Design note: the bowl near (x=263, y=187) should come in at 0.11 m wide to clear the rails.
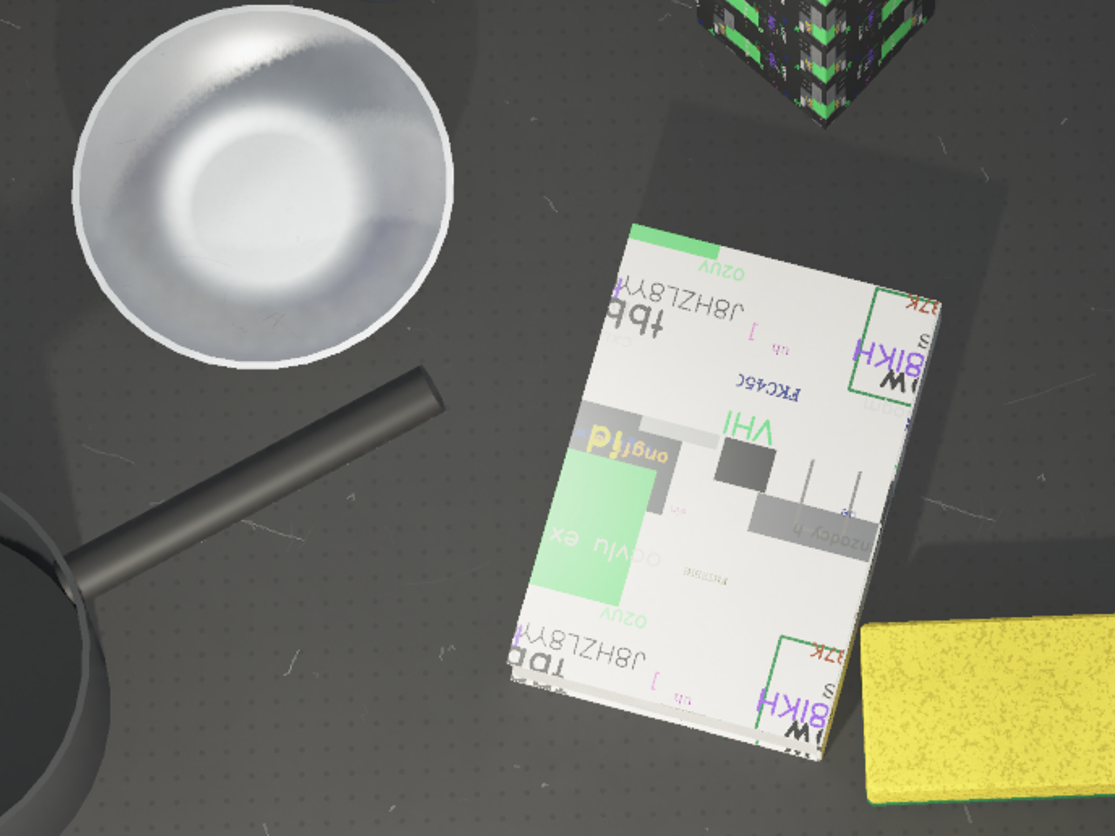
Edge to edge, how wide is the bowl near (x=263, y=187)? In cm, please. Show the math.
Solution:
Distance from the camera ≈ 253.7 cm
Edge pixels: (73, 187), (452, 187)
Span in the image = 452 − 73 = 379 px
Focal length ≈ 5930 px
True span = distance from the camera × span in the image / focal length = 253.7 × 379 / 5930 = 16.2 cm
